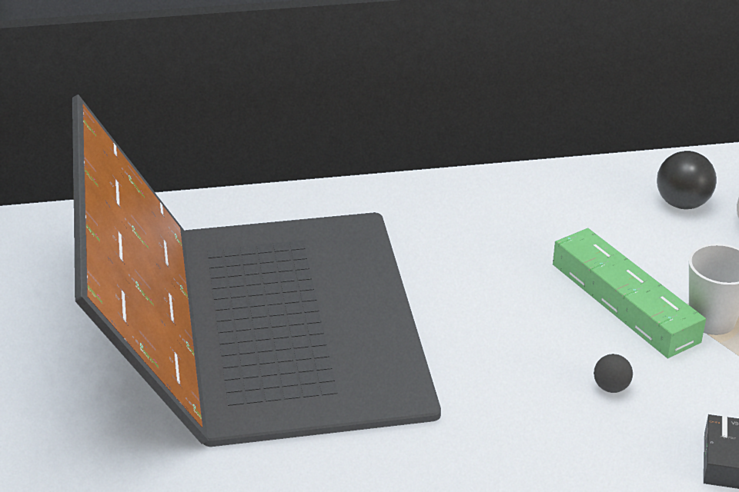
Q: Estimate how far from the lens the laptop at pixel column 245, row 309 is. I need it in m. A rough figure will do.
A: 1.6 m
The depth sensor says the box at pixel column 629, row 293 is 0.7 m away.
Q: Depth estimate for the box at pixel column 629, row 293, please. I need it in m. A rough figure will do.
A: 0.7 m
